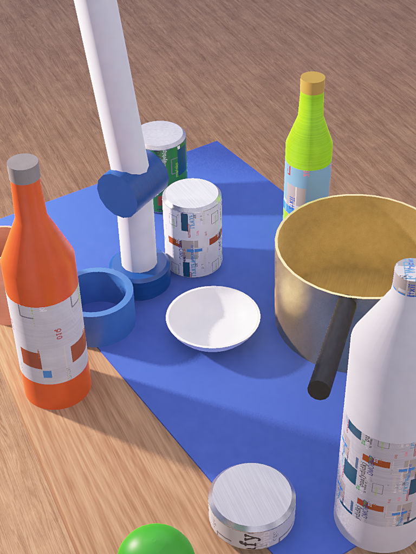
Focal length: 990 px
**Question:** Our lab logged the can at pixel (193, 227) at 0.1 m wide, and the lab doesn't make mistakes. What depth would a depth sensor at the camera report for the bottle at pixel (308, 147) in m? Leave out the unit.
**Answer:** 1.72

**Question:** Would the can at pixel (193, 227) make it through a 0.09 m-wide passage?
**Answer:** No

